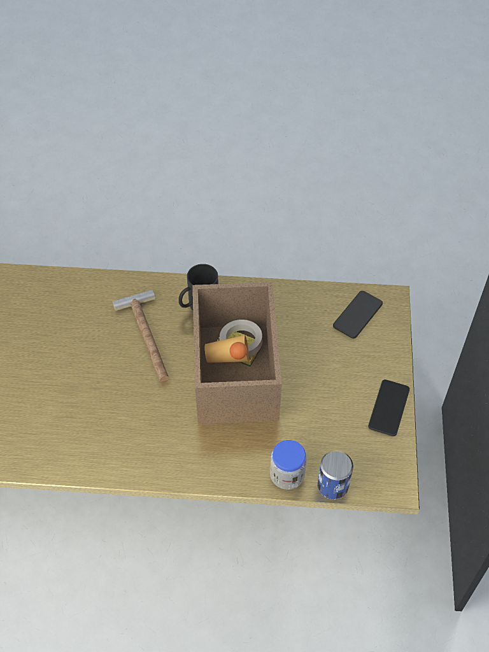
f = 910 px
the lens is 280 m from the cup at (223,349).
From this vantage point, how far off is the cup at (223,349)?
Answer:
About 2.22 m, going by the photo. Is 280 m a typo?
